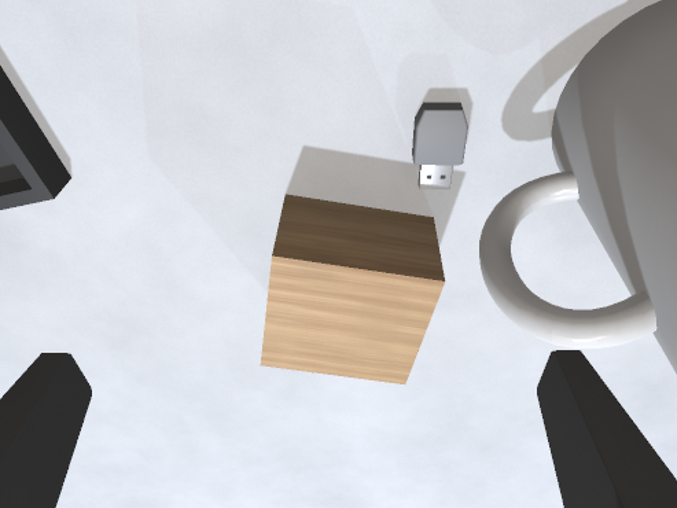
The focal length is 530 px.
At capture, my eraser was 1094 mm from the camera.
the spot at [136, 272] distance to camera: 248 mm
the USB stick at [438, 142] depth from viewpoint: 190 mm
